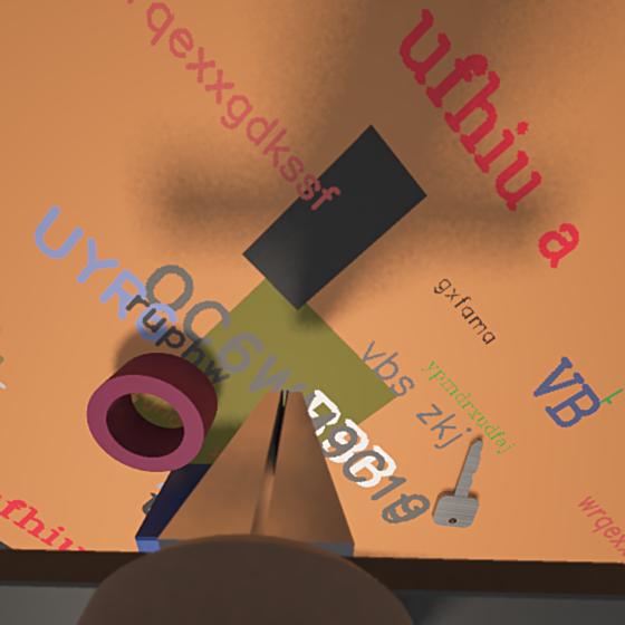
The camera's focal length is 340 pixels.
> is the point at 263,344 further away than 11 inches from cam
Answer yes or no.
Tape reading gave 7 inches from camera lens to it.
no
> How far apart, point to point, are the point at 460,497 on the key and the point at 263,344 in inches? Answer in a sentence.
Going straight from the point at 460,497 on the key to the point at 263,344 covers 6 inches.
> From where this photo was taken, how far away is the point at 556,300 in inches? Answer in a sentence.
The point at 556,300 is at a depth of 6 inches.
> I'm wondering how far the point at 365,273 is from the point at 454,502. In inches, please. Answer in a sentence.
Measured point to point, the point at 454,502 and the point at 365,273 are 6 inches apart.
